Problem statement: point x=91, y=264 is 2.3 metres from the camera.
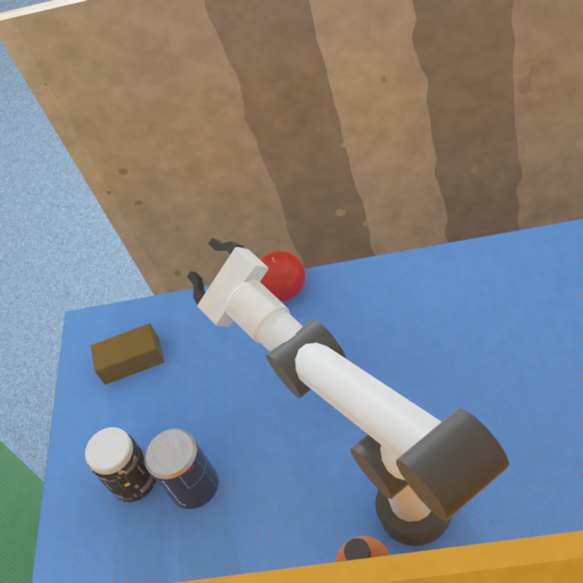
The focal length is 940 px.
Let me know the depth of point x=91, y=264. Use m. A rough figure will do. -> 2.3
